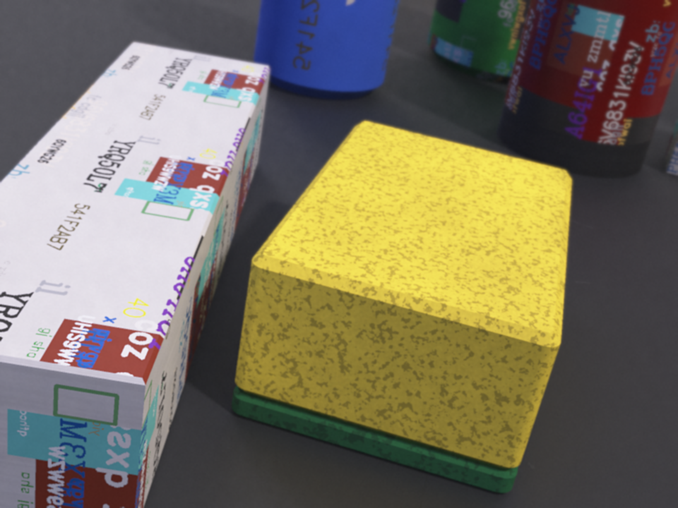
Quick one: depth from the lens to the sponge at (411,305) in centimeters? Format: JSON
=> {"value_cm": 18.2}
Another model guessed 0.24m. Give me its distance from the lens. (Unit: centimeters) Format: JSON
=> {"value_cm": 18.2}
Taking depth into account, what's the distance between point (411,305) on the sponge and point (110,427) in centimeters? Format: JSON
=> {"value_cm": 6.2}
